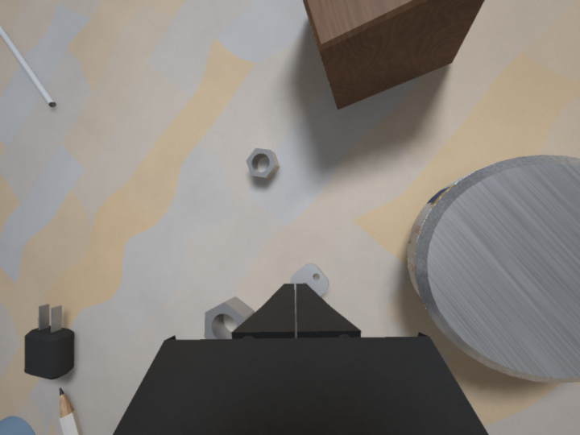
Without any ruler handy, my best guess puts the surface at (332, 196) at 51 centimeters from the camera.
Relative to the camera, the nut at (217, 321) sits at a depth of 17 centimeters.
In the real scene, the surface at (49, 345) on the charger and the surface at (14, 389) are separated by 8.6 centimeters, point to point.
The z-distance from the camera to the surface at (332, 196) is 15.8 centimeters.
